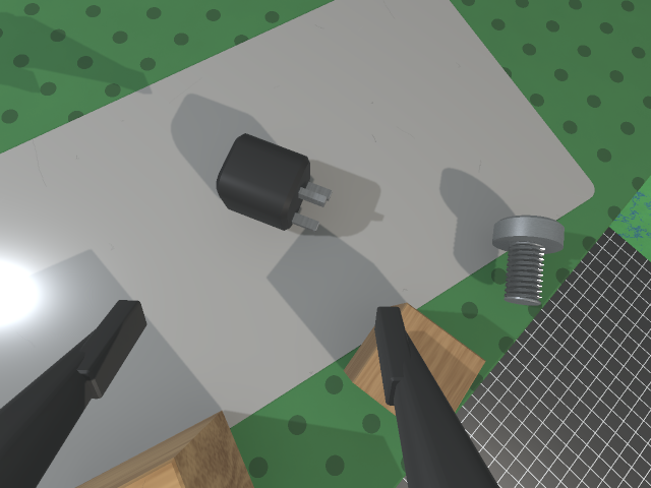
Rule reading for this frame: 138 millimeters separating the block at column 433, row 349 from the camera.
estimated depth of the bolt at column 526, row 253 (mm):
166
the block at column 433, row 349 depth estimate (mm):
138
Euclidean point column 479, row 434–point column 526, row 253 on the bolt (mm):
863
